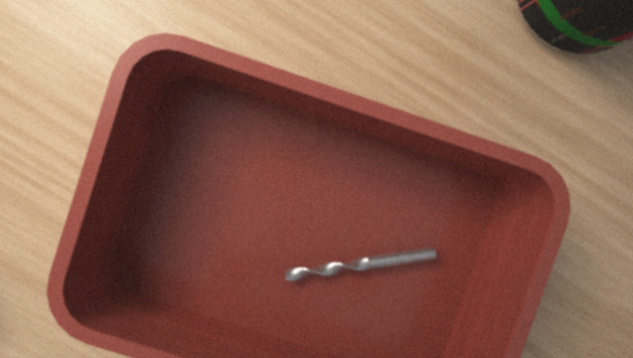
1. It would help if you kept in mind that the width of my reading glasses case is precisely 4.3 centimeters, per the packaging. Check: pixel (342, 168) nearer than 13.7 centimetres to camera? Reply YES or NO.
NO
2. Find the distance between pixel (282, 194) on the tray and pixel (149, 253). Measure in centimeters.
Straight-line distance, pixel (282, 194) on the tray to pixel (149, 253): 6.8 centimetres.
